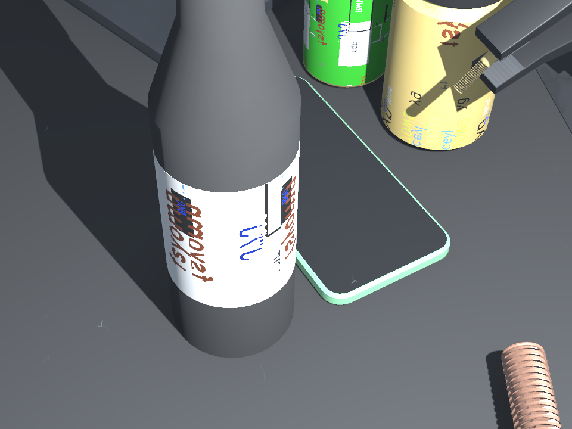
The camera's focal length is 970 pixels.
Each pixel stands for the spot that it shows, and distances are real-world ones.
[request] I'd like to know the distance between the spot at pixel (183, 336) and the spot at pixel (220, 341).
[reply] 0.024 m
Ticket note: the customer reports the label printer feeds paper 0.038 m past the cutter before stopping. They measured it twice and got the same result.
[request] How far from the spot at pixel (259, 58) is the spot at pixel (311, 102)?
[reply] 0.225 m
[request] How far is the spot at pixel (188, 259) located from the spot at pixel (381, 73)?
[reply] 0.231 m
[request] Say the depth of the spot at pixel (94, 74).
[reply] 0.599 m
